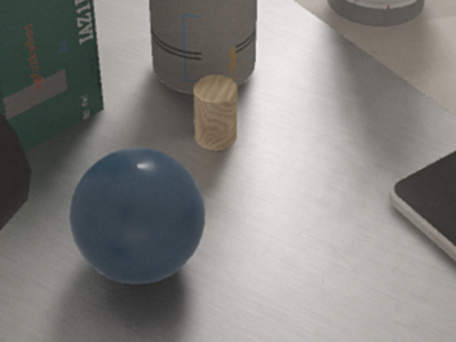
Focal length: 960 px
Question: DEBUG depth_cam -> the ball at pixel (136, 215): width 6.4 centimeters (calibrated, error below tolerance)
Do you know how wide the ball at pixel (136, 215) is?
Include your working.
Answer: Physical span ≈ 6.4 cm (your figure)
No estimate is needed, so the answer is 6.4 cm.
